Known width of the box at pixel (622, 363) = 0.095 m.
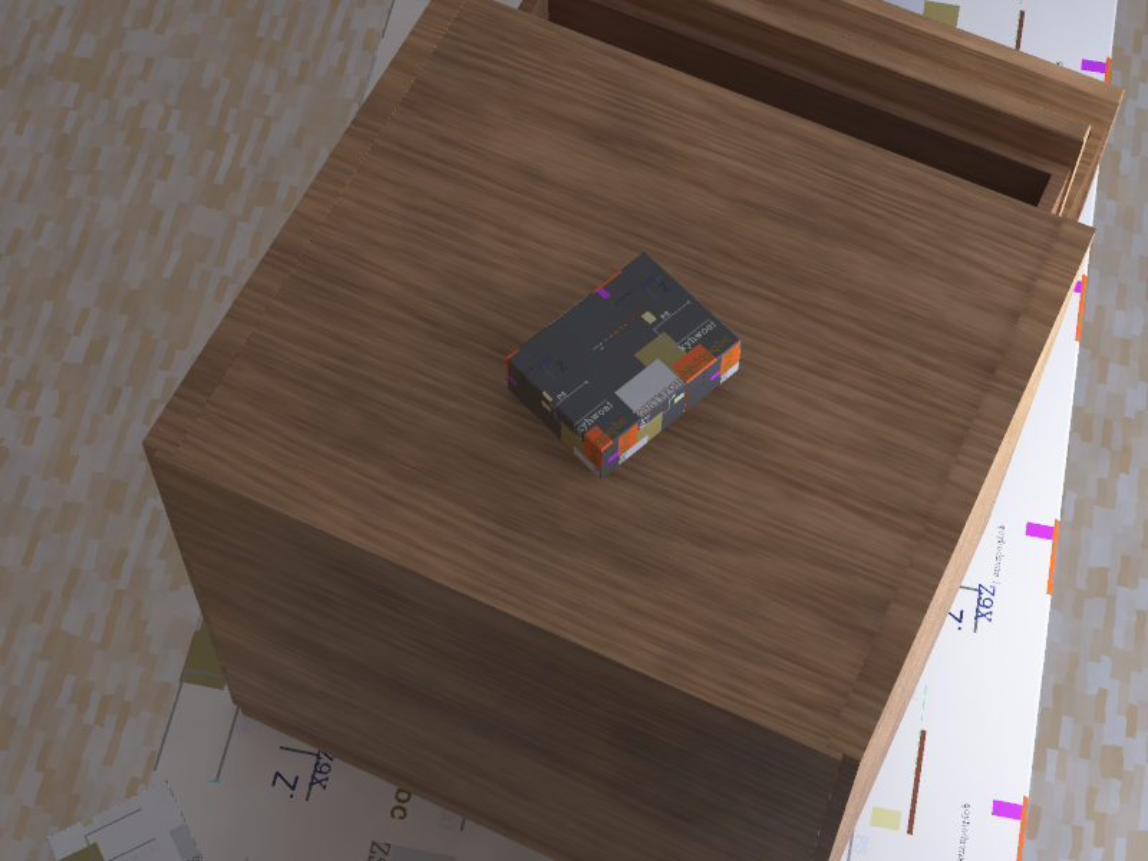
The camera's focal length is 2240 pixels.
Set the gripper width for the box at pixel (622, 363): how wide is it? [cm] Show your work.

True size: about 9.5 cm (from the question)
So the width is 9.5 cm.
